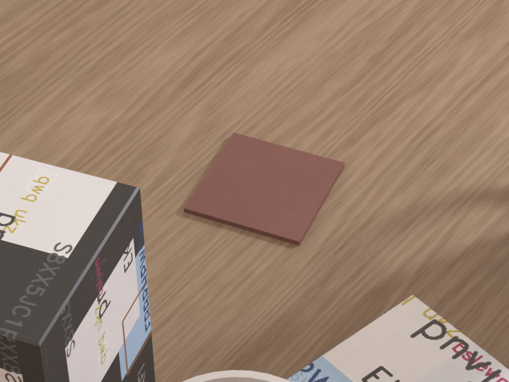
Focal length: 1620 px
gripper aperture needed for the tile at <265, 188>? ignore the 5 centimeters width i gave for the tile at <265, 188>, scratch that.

5.7 centimeters.

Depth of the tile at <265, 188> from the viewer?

74.3 centimeters.

